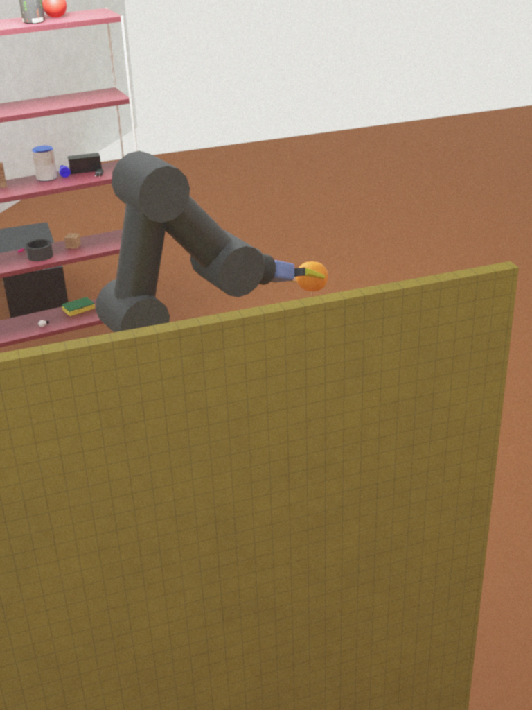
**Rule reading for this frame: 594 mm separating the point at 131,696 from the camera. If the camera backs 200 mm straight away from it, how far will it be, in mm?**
It works out to 794 mm.

